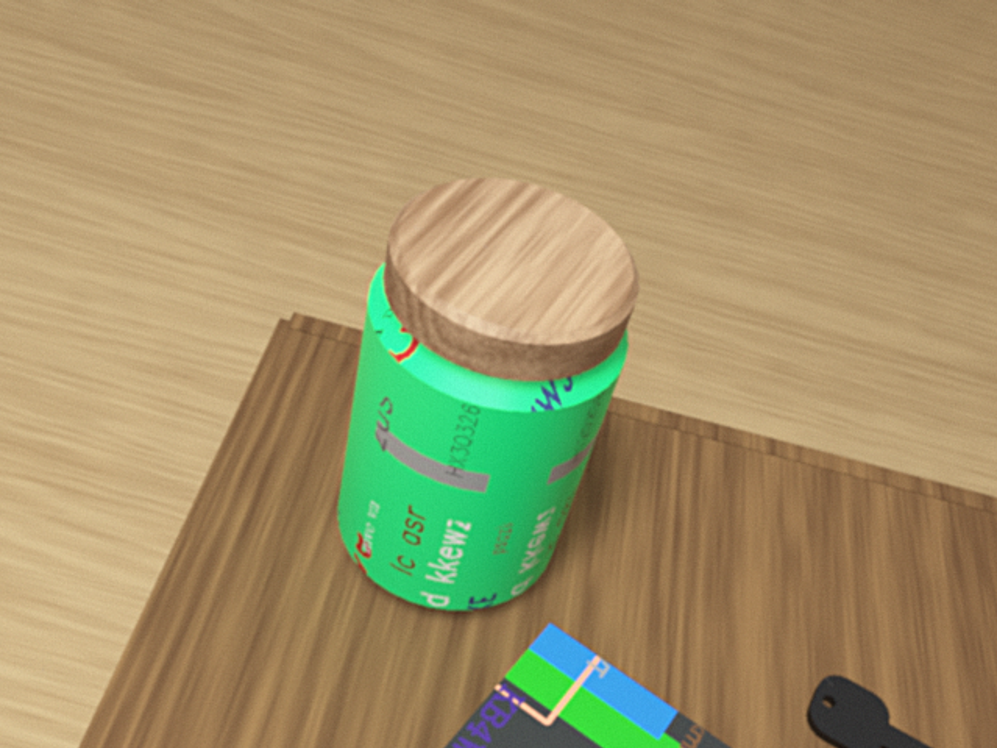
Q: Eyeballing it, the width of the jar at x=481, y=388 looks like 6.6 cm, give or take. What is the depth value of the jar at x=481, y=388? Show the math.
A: True span ≈ 6.0 cm
Edge pixels: (357, 372), (603, 417)
Span in pixels = √((603 - 357)² + (417 - 372)²) = 250 px
Focal length ≈ 1130 px
Depth = focal length × true span / span in pixels = 1130 × 6.0 / 250 = 27.1 cm
